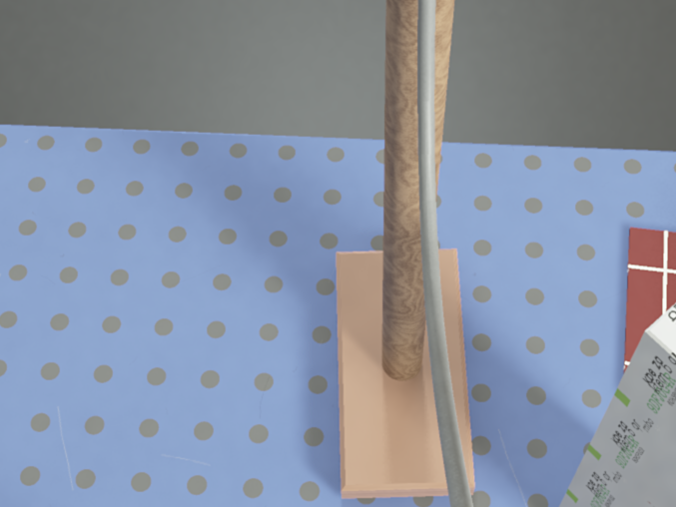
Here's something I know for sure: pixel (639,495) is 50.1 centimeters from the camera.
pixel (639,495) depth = 50.1 centimeters
